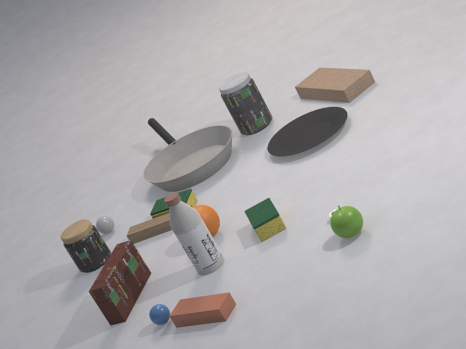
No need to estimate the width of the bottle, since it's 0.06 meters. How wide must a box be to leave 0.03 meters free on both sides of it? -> Going by the figure you gave, it's 0.12 meters.
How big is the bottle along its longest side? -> 0.18 meters end to end.
